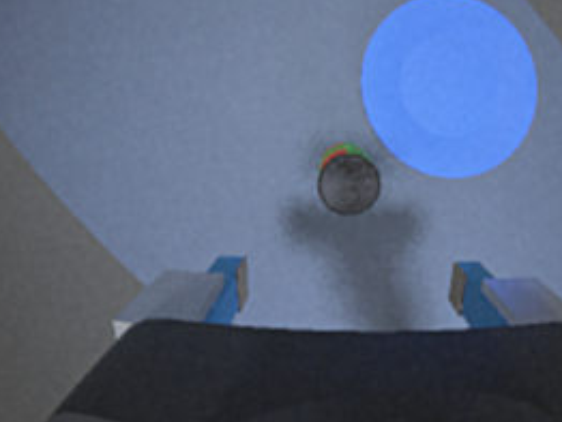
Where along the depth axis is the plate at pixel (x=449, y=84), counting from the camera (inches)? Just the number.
17.8
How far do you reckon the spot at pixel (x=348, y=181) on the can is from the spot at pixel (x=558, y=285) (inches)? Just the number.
17
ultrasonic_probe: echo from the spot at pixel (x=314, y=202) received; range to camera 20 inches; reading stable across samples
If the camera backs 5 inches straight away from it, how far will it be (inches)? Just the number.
25
